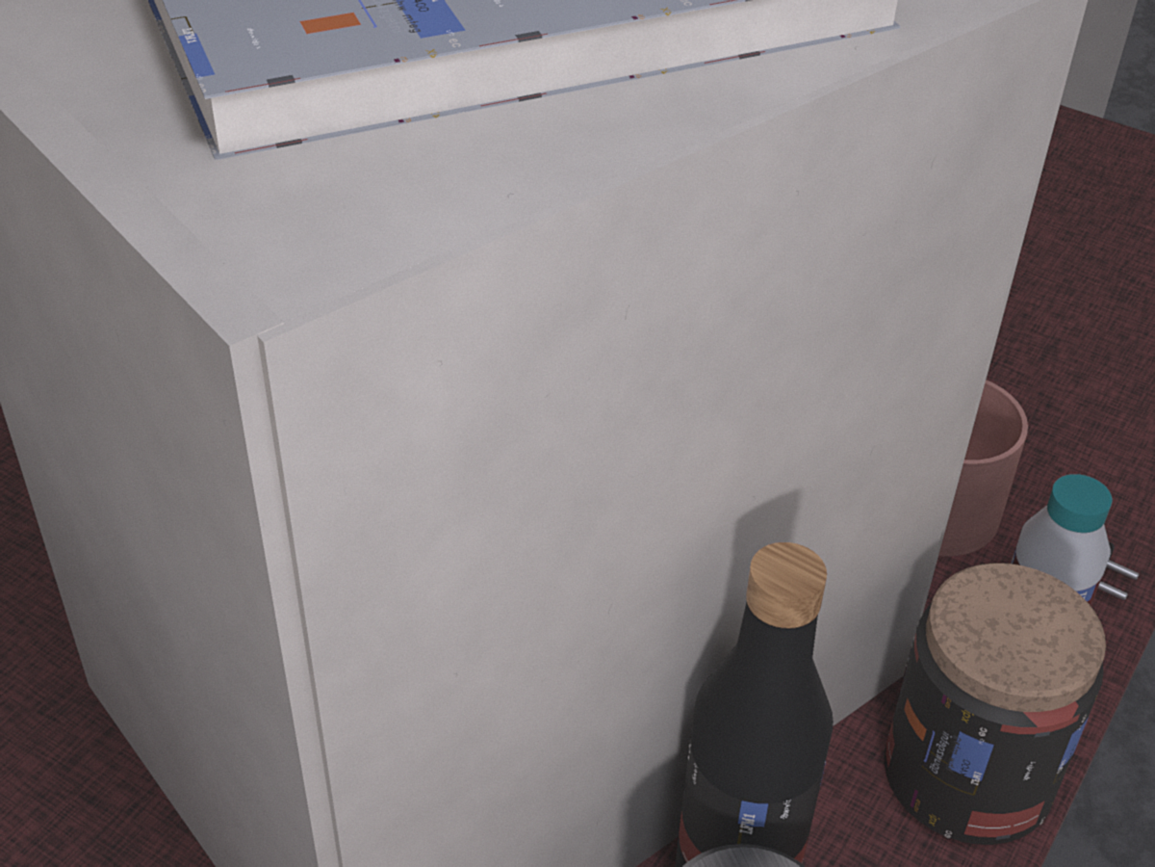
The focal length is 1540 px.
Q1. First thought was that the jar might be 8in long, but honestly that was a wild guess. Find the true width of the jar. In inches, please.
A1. about 3in

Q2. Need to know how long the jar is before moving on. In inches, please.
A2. about 6in

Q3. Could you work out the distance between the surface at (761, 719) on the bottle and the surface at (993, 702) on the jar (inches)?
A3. about 5in

